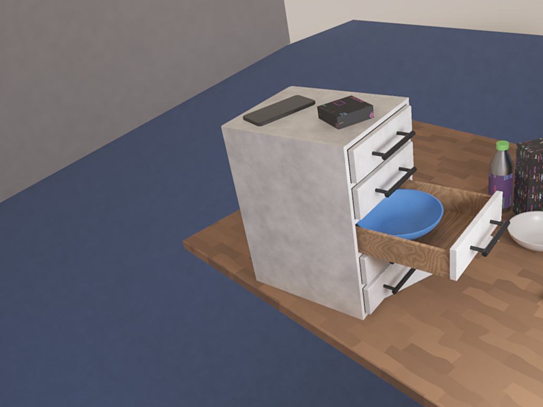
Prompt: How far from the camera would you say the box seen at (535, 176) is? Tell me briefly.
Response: Its depth is about 1337 millimetres.

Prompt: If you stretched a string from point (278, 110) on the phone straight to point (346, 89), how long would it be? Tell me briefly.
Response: Just about 3945 millimetres.

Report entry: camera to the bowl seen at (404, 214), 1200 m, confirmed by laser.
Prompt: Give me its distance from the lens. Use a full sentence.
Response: I think there's been a mix-up: it looks like 1209 millimetres, not 1200 m.

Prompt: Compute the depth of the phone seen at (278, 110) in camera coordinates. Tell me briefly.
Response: Depth: 1194 millimetres.

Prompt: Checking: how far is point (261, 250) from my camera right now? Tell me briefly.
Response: It's roughly 1317 millimetres from the lens.

